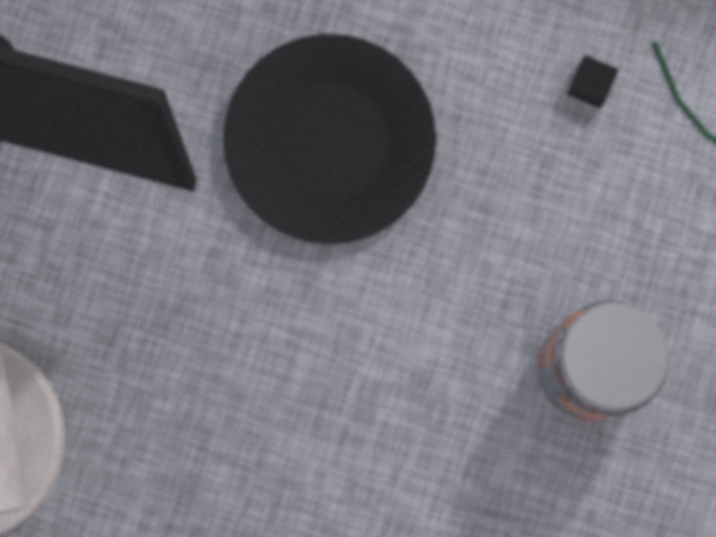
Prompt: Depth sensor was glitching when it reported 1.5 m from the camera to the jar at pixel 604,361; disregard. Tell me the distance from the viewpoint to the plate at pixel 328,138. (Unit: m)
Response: 1.592 m.

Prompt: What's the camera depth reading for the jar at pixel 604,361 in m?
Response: 1.452 m.

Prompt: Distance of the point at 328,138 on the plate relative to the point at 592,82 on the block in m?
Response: 0.185 m.

